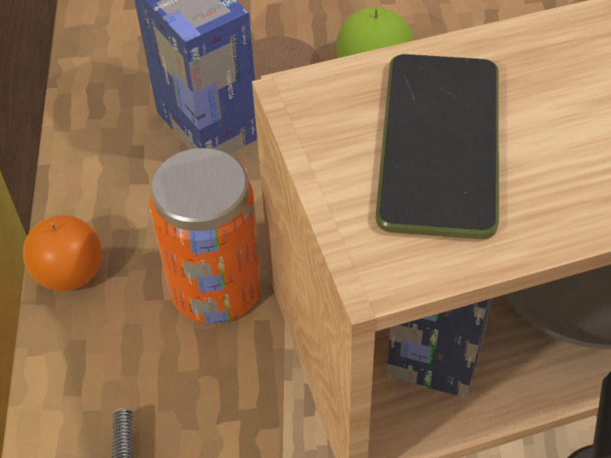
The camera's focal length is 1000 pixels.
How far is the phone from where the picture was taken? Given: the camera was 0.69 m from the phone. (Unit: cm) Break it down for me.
Distance from the camera = 69.0 cm (given)
Answer: 69.0 cm
